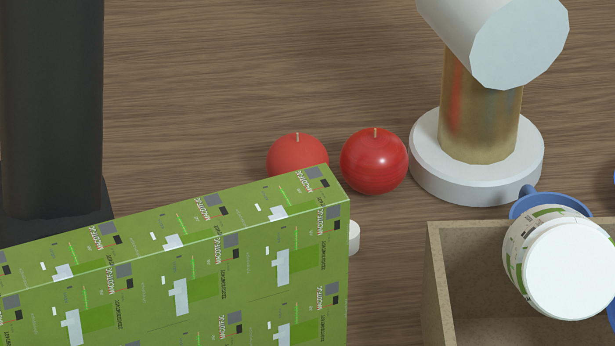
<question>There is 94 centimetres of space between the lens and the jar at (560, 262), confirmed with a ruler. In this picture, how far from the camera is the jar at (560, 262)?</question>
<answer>94 centimetres.</answer>
